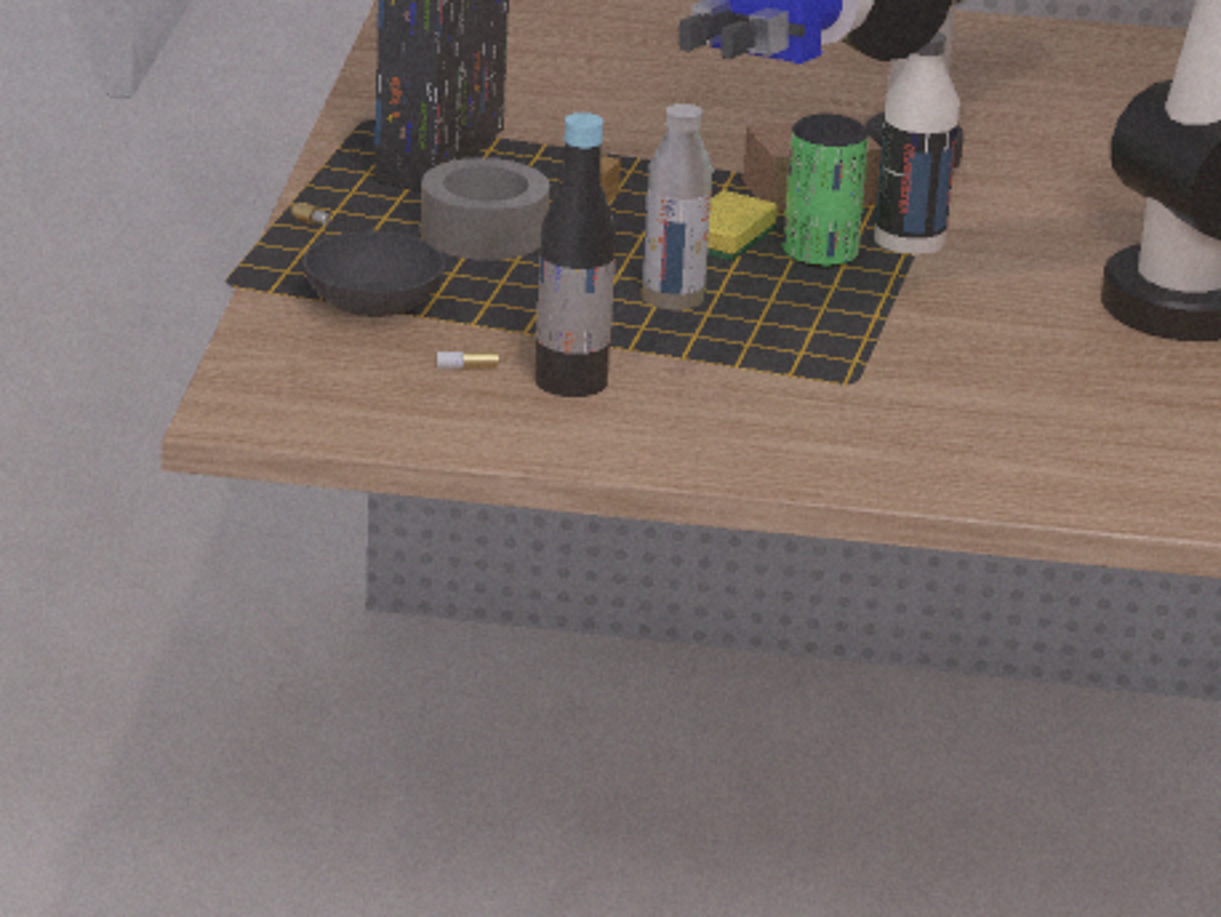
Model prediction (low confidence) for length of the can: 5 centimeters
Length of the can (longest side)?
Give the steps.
Distance ~ 313.5 cm
Edge pixels: (819, 266), (831, 114)
Size in the image = sqrt((831 - 819)**2 + (266 - 114)**2) = 152 px
Focal length ~ 3600 px
Real size = distance * size in the image / focal length = 313.5 * 152 / 3600 = 13.2 cm
